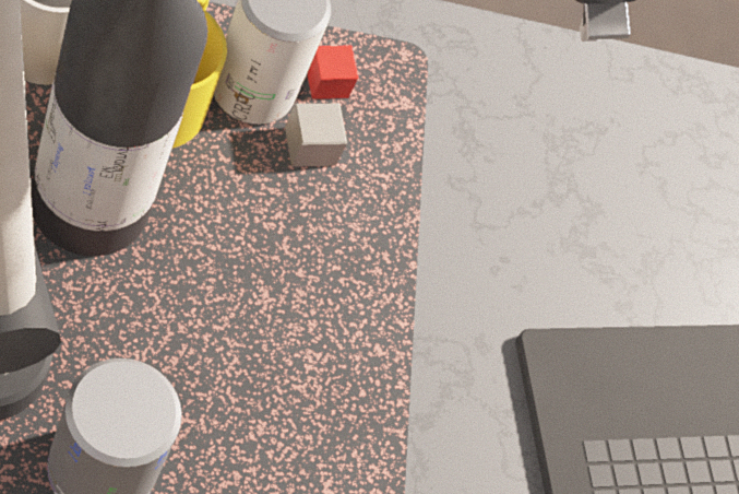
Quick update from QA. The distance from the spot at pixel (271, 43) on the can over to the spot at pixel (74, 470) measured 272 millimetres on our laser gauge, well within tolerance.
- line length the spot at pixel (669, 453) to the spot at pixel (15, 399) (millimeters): 379
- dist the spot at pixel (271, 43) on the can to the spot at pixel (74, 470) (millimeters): 272
